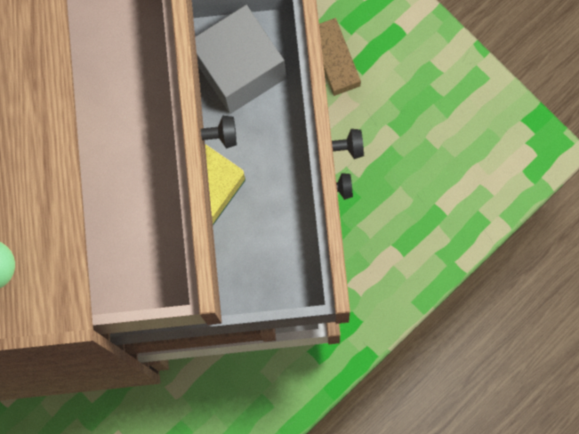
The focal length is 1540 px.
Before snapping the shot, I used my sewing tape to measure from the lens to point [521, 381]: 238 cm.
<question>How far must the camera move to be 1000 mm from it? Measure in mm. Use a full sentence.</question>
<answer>That would be 1380 mm.</answer>
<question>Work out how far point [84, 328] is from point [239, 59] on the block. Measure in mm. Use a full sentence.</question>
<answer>In the real scene, point [239, 59] on the block and point [84, 328] are separated by 300 mm, point to point.</answer>
